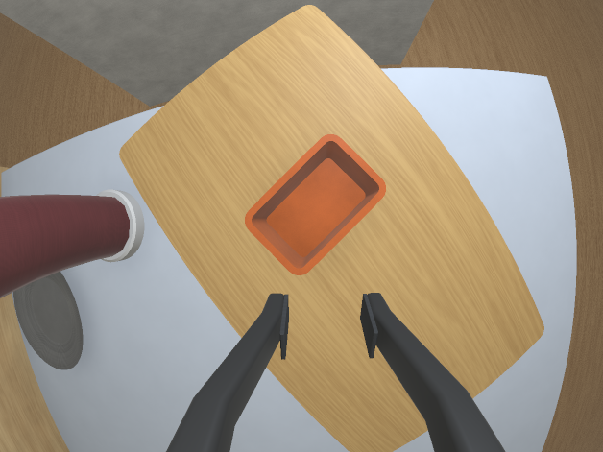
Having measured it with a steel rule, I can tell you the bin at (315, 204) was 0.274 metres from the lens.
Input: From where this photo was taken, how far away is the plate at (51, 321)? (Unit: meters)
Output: 0.299 metres.
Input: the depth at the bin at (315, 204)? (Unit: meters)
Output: I'll go with the given 0.274 metres.
